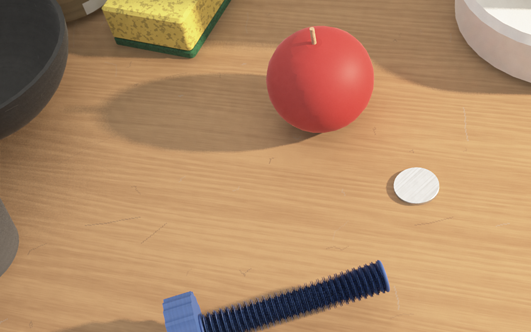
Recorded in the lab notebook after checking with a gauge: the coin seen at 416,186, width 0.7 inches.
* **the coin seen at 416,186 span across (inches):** 0.7
